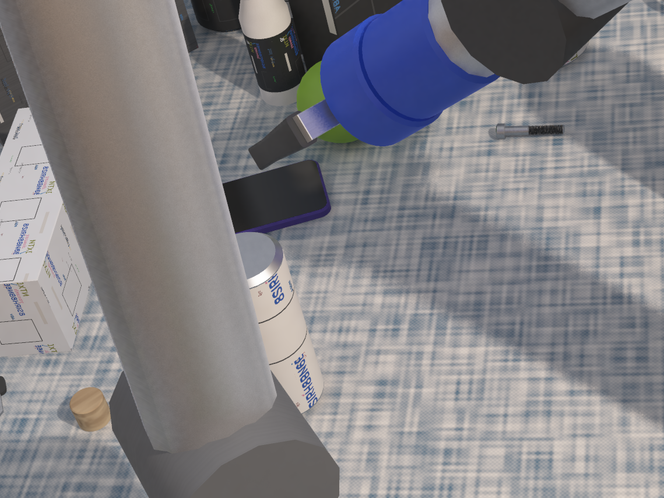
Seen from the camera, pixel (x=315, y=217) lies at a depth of 110.8 cm.
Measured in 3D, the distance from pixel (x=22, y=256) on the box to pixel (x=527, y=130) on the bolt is 40.6 cm.
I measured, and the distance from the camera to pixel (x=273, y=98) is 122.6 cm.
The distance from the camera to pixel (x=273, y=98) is 122.6 cm.
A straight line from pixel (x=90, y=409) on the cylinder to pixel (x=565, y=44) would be 42.4 cm long.
